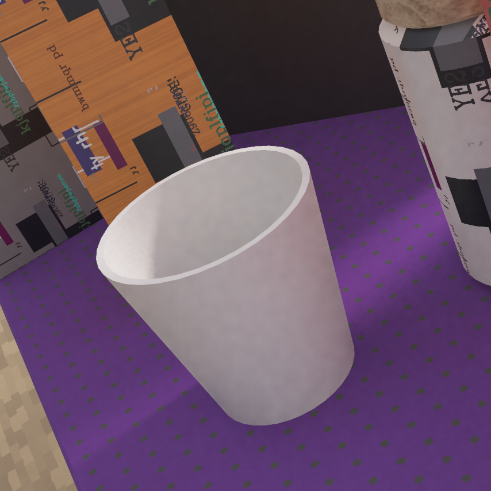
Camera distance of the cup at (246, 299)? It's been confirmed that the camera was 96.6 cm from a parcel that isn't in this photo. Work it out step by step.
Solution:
Actual size ~ 7.5 cm
Endpoints: (171, 351), (321, 218)
Apparent size = sqrt((321 - 171)**2 + (351 - 218)**2) = 200 px
Focal length ~ 970 px
Distance = focal length * actual size / apparent size = 970 * 7.5 / 200 = 36.4 cm
